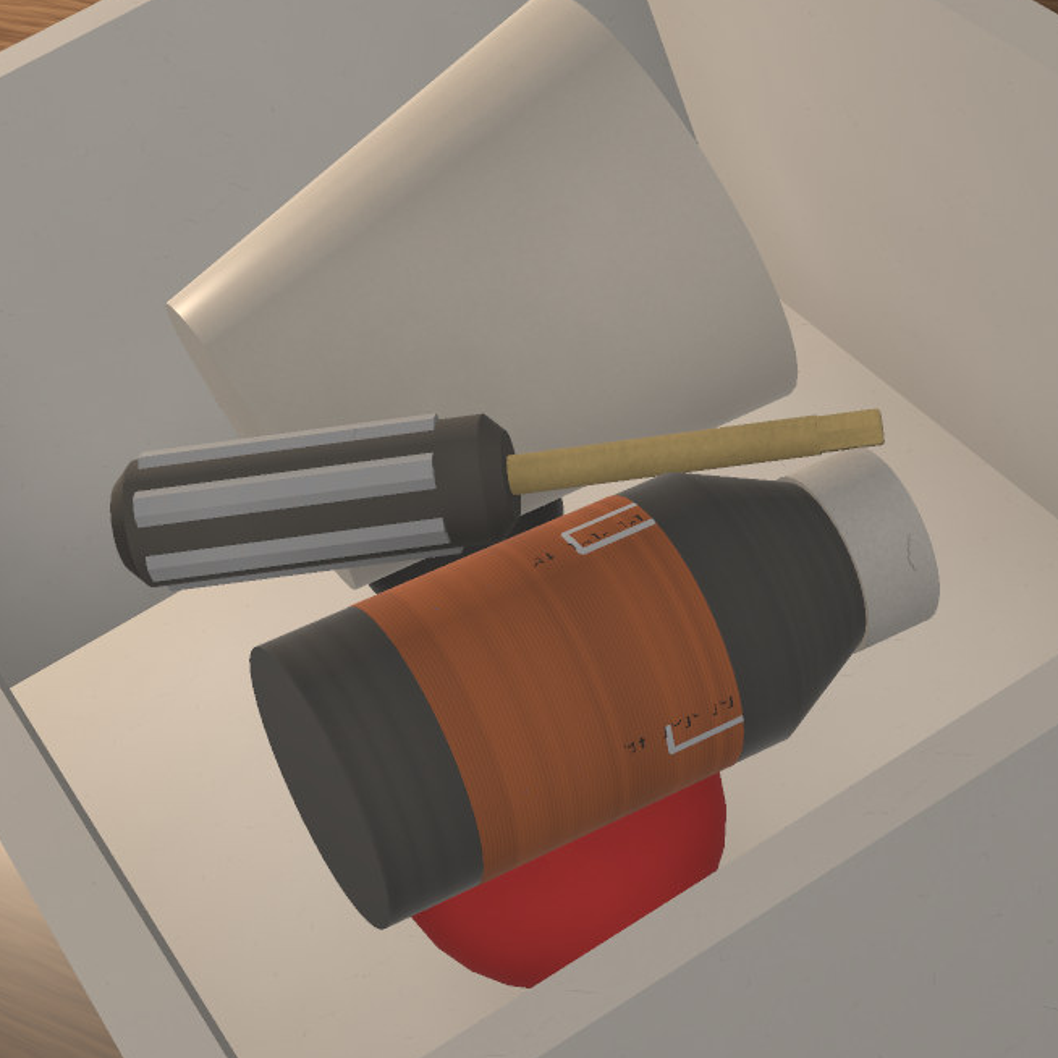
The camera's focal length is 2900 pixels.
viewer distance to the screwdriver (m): 0.446
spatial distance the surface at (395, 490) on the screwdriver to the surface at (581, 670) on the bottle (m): 0.053
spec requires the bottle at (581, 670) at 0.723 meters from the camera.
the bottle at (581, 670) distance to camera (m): 0.415
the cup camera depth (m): 0.483
